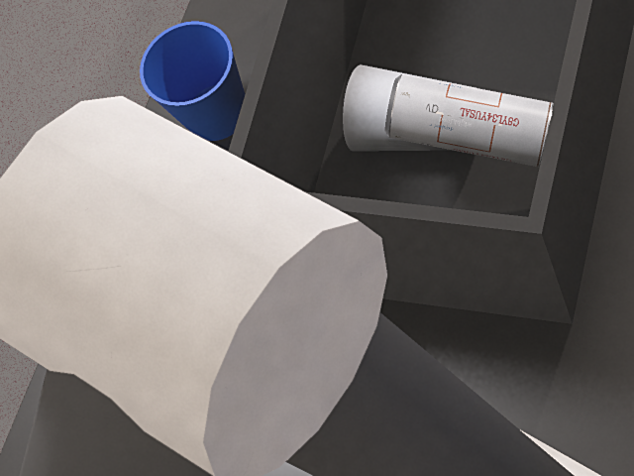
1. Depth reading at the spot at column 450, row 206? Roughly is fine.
146 cm.
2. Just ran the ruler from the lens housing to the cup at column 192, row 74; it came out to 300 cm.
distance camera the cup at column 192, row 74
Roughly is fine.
300 cm.
